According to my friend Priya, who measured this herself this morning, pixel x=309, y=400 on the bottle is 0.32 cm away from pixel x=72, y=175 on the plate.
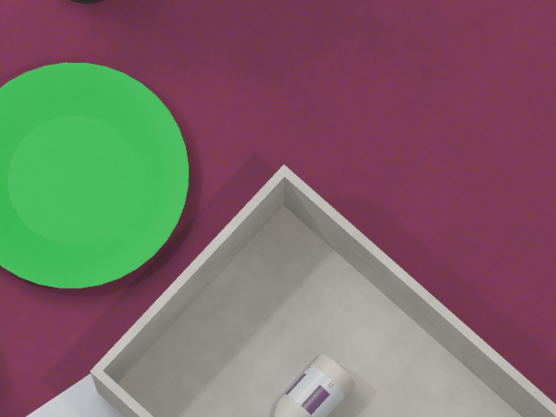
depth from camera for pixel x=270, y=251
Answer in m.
2.66m.
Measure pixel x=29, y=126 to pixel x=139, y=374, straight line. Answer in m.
0.26m.
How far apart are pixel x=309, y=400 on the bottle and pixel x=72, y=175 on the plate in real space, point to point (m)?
About 0.32m, going by the photo. Is 0.32 cm a typo?
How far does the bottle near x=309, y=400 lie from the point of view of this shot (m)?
2.58m.
